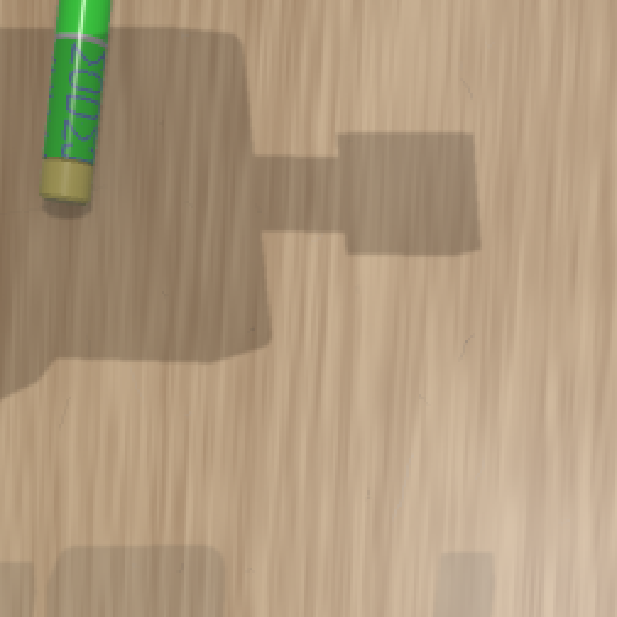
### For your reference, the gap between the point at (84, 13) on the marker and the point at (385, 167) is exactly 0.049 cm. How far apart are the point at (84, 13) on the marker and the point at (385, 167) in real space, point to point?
About 9 cm, going by the photo. Is 0.049 cm a typo?

